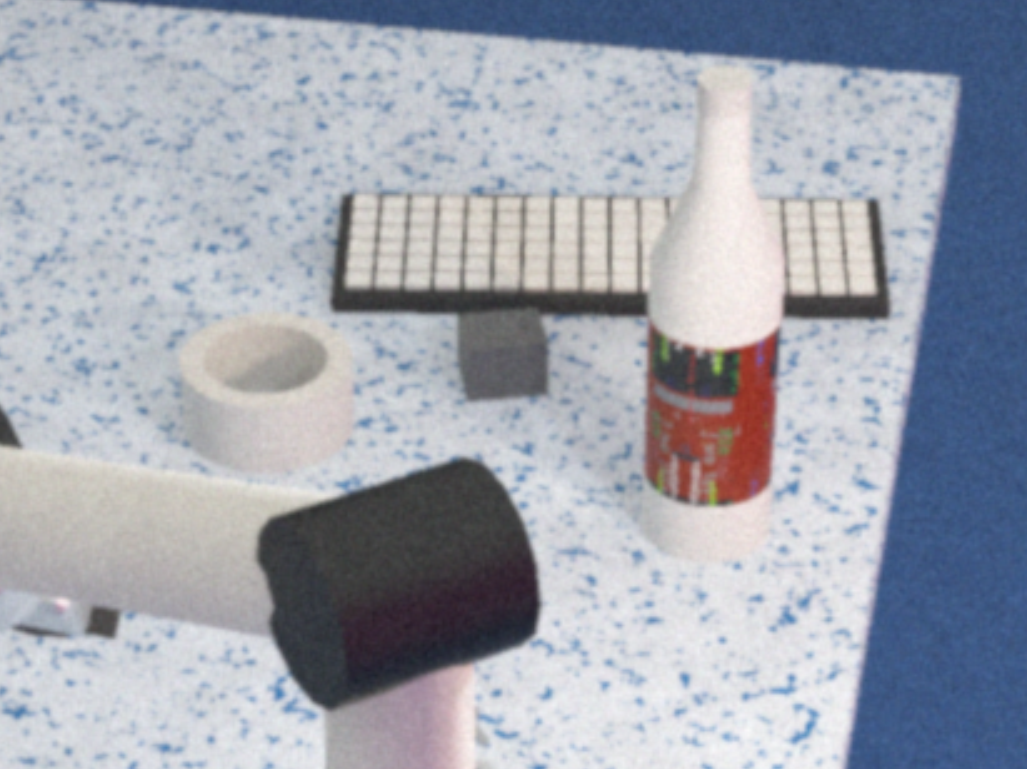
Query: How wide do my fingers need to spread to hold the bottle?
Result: Roughly 0.07 m.
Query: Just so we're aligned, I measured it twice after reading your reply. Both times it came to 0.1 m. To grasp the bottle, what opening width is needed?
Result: 0.1 m, as you mentioned.
